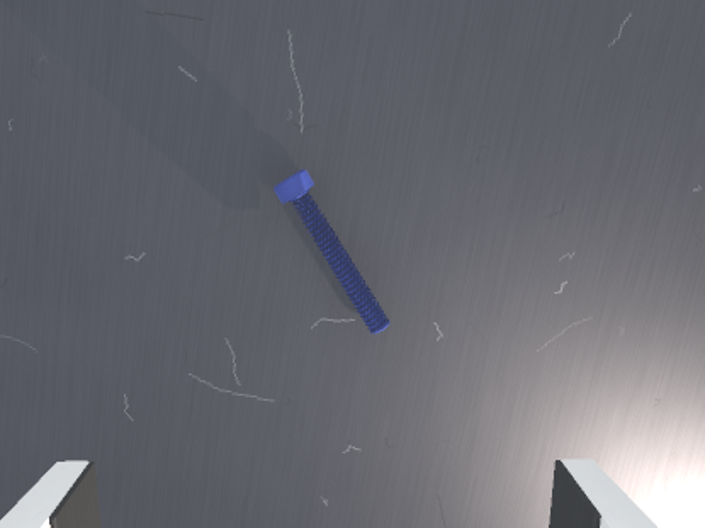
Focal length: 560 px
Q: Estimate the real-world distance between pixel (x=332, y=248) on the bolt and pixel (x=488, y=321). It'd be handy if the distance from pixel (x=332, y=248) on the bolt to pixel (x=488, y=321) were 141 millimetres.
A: Close to 47 millimetres.
